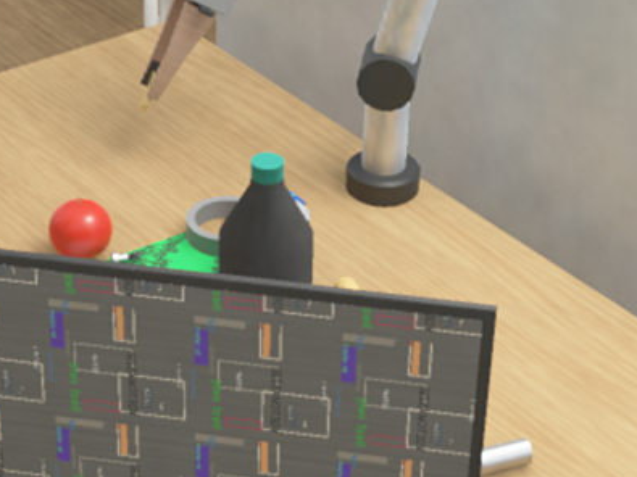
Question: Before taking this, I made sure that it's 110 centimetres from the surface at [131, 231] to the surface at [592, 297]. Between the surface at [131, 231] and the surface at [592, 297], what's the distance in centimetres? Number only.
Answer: 110

